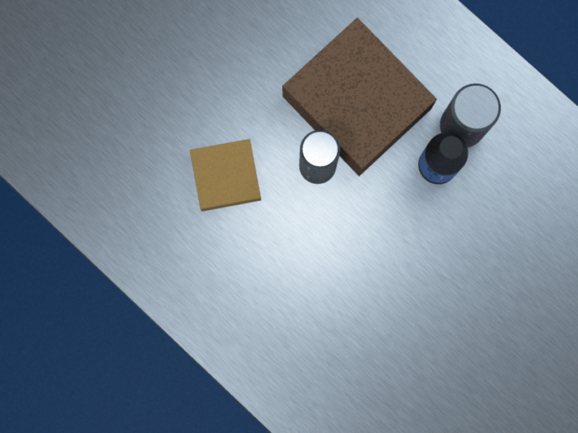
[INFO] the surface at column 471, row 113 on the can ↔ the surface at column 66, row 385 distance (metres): 1.27
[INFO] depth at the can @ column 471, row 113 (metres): 1.49
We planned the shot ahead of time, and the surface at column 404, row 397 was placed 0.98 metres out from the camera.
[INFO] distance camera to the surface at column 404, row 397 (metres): 0.98
